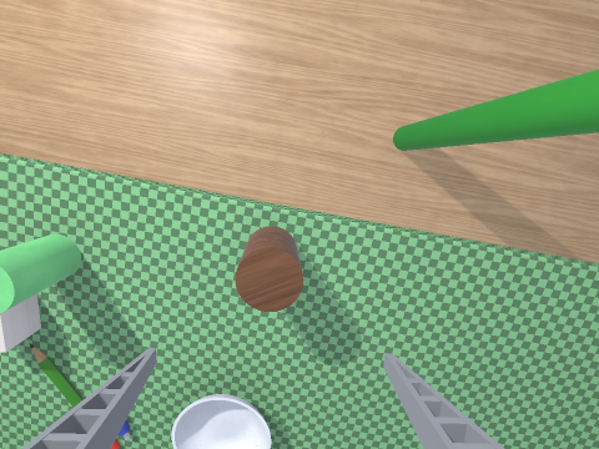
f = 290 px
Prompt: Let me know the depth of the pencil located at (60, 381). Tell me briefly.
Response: Estimated at 276 millimetres.

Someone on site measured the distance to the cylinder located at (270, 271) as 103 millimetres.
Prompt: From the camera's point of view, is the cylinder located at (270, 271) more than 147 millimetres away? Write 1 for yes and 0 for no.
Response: 0

